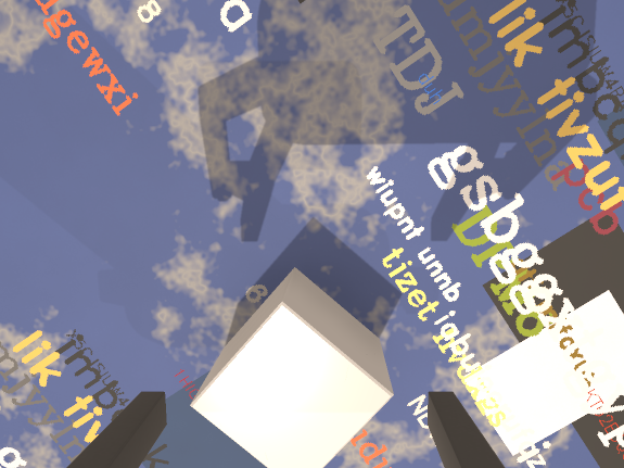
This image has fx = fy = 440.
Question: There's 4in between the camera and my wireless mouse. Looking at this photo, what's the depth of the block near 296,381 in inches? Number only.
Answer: 6.1

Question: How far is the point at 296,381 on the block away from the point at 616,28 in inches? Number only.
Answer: 7.4

